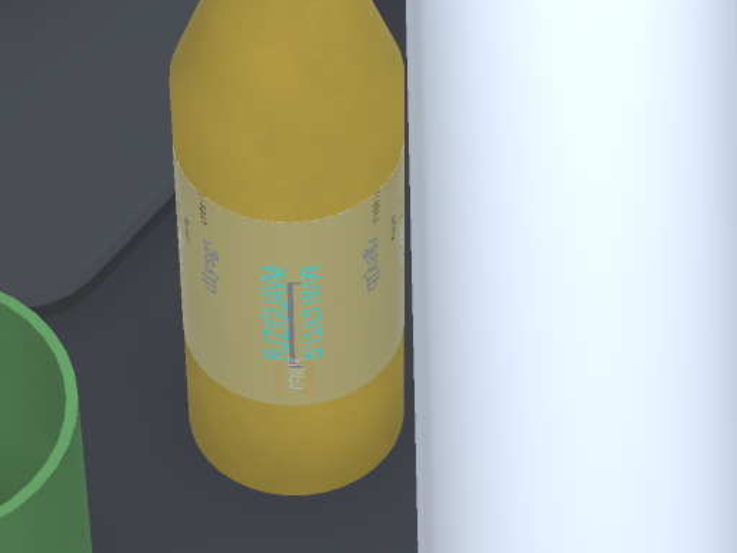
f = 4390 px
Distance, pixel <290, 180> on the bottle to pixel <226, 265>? ~4.2 centimeters
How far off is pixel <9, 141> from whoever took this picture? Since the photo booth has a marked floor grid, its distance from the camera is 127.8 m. That 127.8 m doesn't fit this picture. I'd estimate 127.8 centimeters.
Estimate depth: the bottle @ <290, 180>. ~110.7 centimeters
